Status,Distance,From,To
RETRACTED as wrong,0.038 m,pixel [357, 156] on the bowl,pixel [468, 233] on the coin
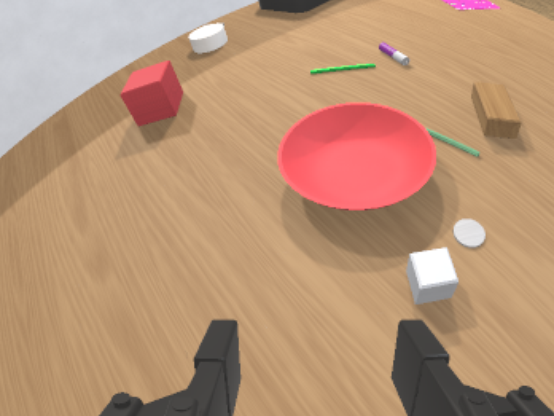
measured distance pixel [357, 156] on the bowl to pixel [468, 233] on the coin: 0.103 m
